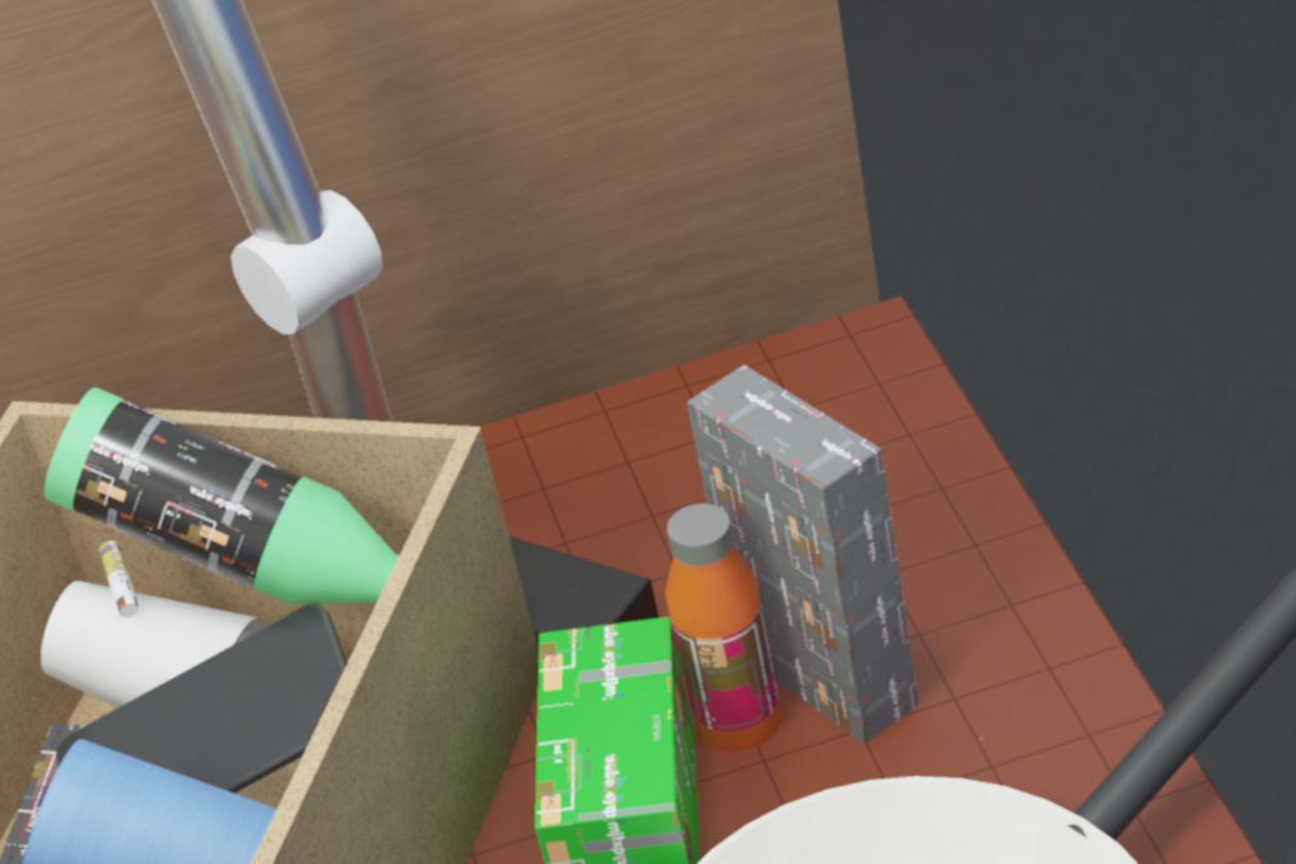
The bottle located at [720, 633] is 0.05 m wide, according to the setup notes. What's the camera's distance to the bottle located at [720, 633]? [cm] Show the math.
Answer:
Physical size = 5.0 cm (given)
Opposite edges: (674, 637), (763, 618)
Size in pixels = sqrt((763 - 674)^2 + (637 - 618)^2) = 91 px
Focal length ≈ 2790 px
Depth = focal length * physical size / size in pixels = 2790 * 5.0 / 91 = 153.3 cm
